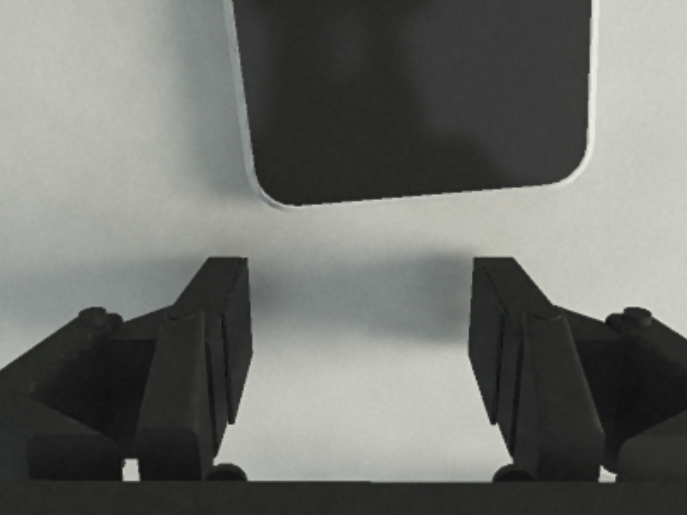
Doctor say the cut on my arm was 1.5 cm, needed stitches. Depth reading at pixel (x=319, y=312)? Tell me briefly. The range from the camera to pixel (x=319, y=312) is 15.9 cm.
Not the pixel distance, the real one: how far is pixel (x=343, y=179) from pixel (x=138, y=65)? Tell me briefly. In the real scene, pixel (x=343, y=179) and pixel (x=138, y=65) are separated by 4.7 cm, point to point.
